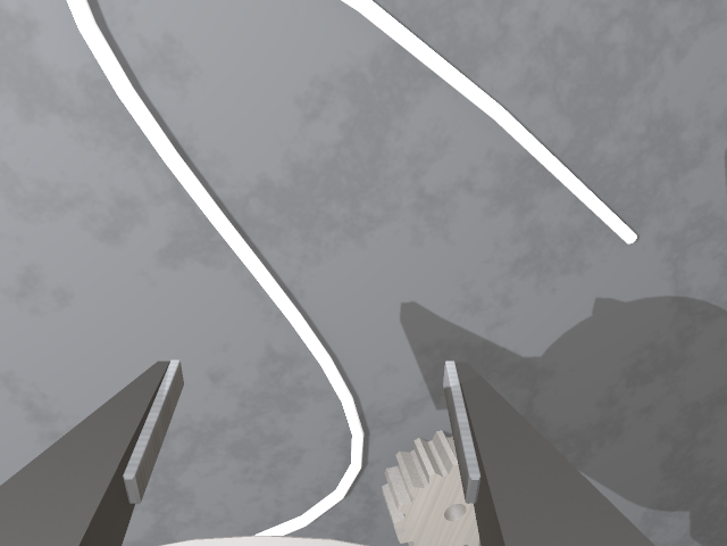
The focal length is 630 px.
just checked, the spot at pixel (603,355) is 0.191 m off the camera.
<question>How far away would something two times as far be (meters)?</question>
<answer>0.382</answer>
